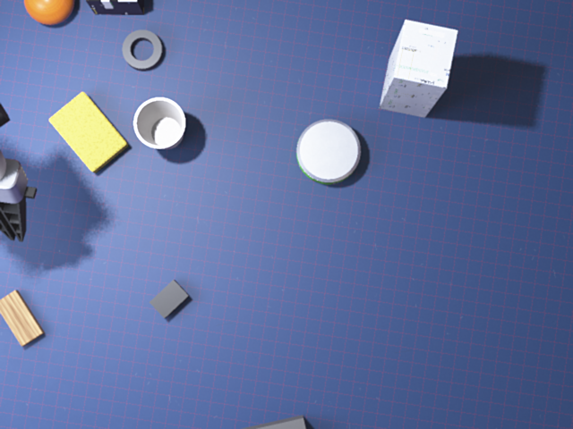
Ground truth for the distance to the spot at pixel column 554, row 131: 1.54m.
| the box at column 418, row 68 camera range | 1.33m |
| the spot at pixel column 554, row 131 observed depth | 1.54m |
